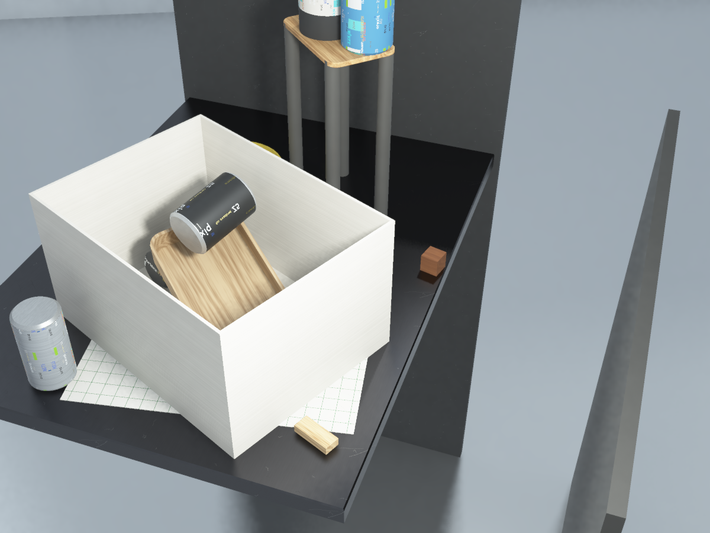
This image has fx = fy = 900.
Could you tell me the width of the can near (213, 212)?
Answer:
72mm
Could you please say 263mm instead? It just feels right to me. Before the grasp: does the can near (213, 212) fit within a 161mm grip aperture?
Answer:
Yes
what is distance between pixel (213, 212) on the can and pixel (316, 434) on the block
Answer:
347mm
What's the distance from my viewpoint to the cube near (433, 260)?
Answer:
1430mm
